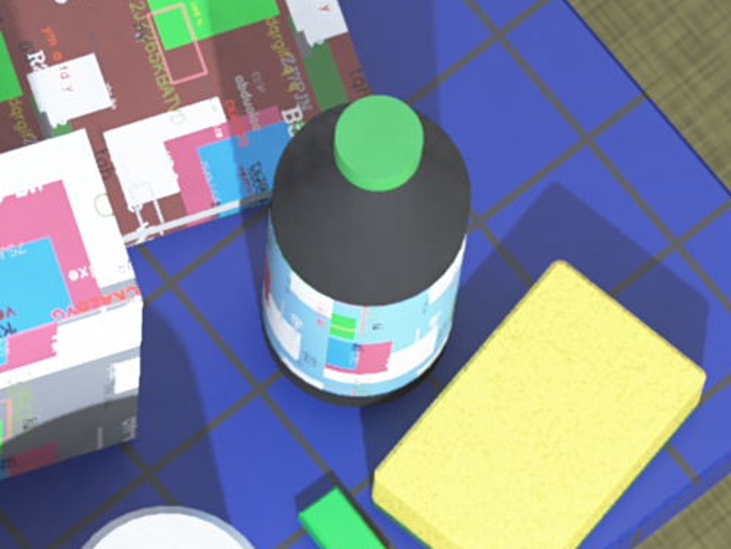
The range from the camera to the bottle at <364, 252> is 279 centimeters.
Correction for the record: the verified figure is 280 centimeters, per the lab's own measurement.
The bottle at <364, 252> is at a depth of 280 centimeters.
